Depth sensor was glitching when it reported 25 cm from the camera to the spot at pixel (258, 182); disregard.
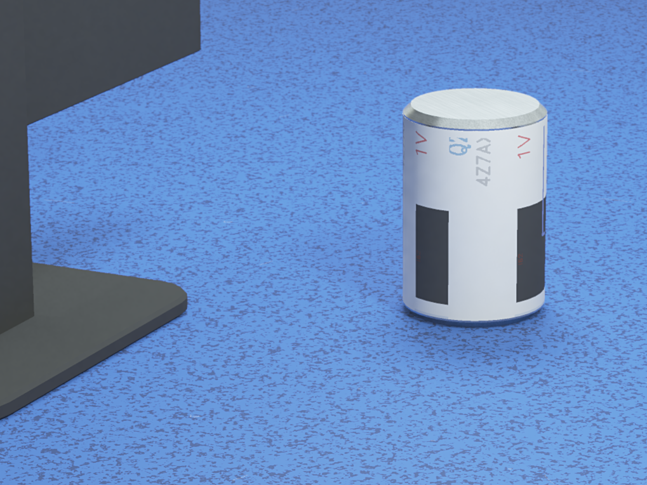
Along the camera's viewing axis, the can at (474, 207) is 153 cm out.
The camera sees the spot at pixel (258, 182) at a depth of 183 cm.
